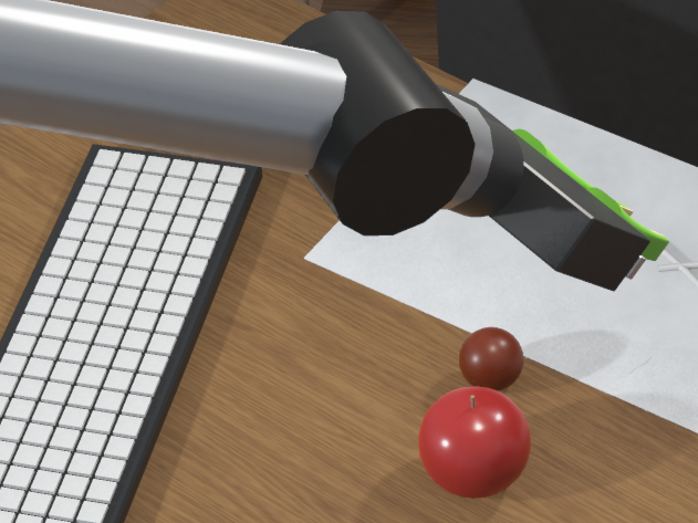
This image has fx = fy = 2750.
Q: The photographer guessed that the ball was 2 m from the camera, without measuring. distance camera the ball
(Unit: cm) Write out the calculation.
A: Physical size: about 4.2 cm
Opposite edges: (459, 359), (522, 359)
Size in pixels = 522 - 459 = 63 px
Depth = focal length * physical size / size in pixels = 2750 * 4.2 / 63 = 183.3 cm
